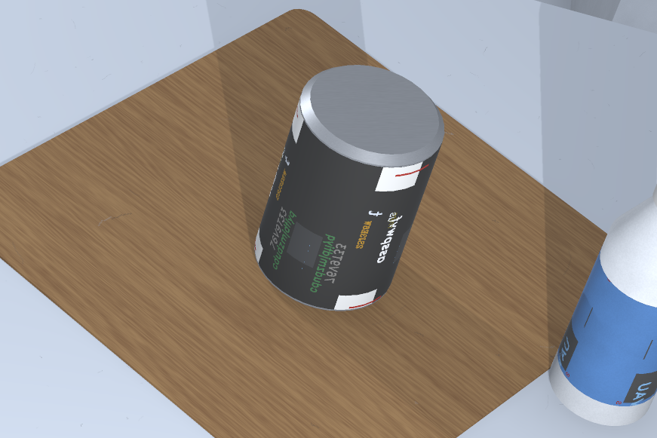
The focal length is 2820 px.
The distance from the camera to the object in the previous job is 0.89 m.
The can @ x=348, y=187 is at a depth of 1.4 m.
